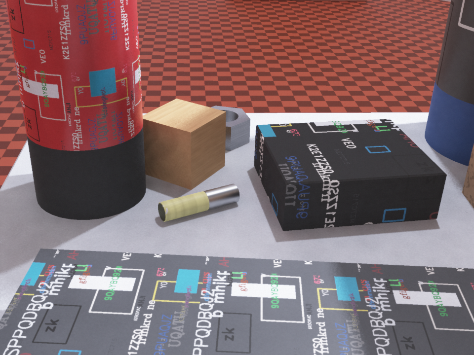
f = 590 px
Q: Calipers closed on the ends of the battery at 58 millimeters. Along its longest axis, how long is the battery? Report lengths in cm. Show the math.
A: Actual size = 5.8 cm (your figure)
So the length is 5.8 cm.
